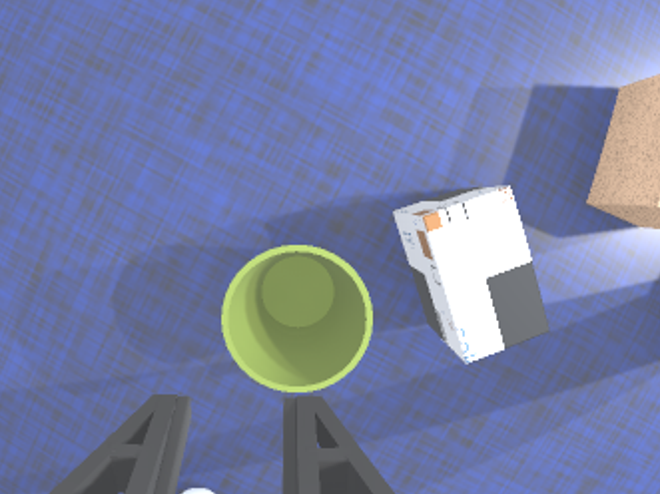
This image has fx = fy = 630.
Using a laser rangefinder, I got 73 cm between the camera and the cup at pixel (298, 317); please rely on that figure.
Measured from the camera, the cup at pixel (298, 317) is 73 cm away.
